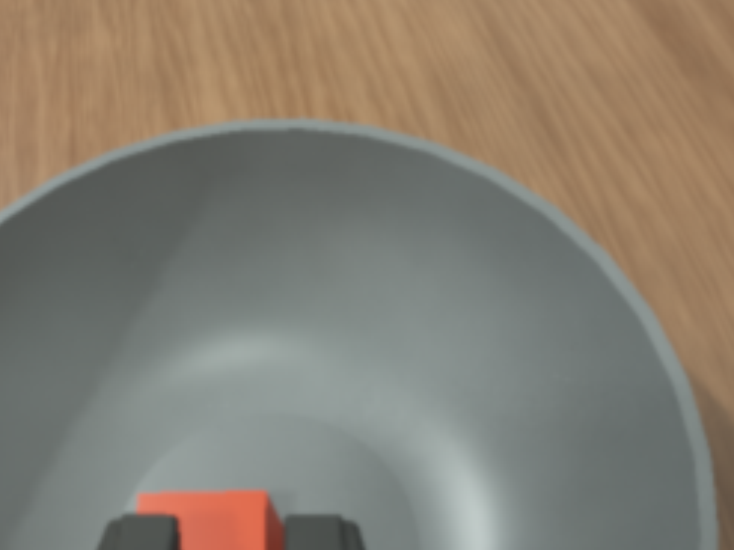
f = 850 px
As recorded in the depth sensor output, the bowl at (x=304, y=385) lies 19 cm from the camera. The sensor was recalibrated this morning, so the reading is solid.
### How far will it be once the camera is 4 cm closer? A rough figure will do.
15 cm.

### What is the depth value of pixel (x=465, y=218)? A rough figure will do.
17 cm.

